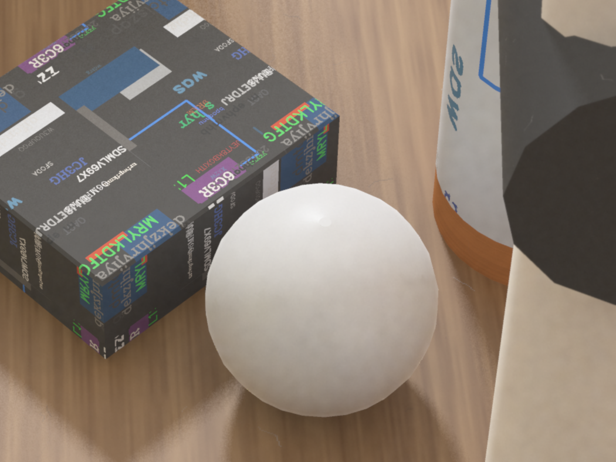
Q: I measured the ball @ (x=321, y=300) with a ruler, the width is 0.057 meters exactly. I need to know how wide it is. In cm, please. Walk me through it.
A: Physical size ≈ 5.7 cm (as stated)
There's nothing to calculate: the width is 5.7 cm.
